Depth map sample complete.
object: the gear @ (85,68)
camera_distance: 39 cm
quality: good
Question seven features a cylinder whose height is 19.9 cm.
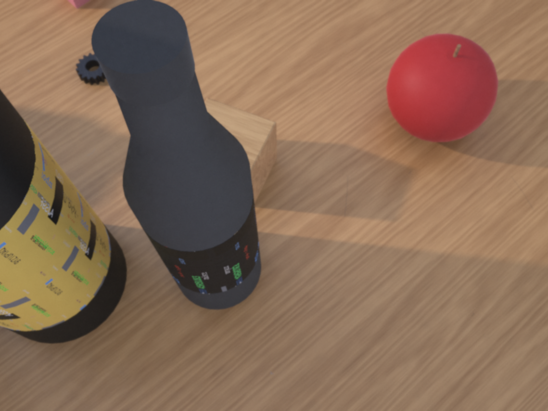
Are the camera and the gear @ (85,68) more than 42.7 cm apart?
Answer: Nope
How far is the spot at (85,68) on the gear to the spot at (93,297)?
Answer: Approx. 18 cm
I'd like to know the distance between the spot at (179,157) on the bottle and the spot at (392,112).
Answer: Approx. 20 cm
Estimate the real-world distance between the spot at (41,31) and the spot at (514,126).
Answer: Approx. 35 cm
